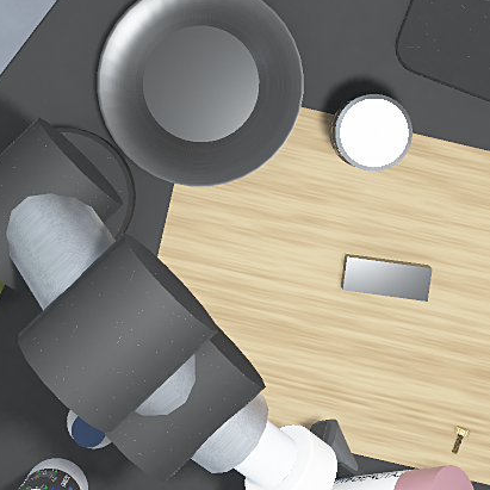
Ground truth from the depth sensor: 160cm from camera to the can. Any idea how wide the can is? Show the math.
Depth ≈ 160.0 cm (given)
Edge pixels: (329, 132), (411, 132)
Size in the image = 411 - 329 = 82 px
Focal length ≈ 1380 px
True size = depth * size in the image / focal length = 160.0 * 82 / 1380 = 9.5 cm
